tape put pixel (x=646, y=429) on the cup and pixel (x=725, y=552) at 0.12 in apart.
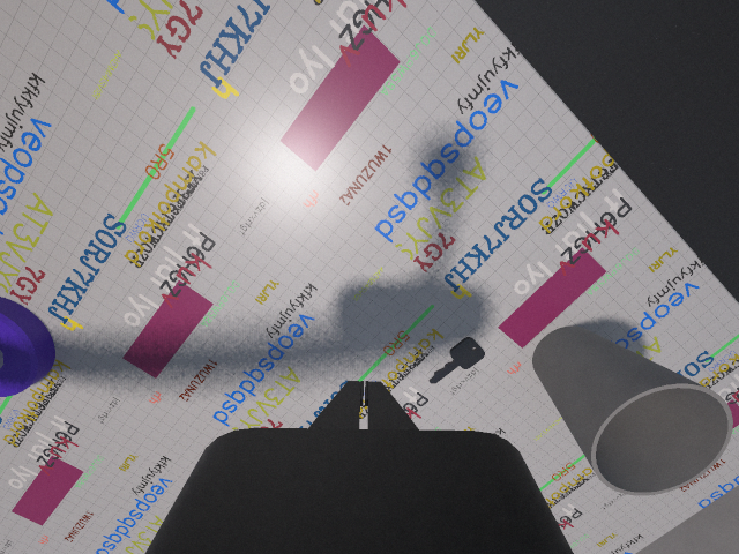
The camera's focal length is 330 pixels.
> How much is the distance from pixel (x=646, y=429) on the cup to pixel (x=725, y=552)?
It looks closer to 16.2 in, so I'd double-check that 0.12 in.
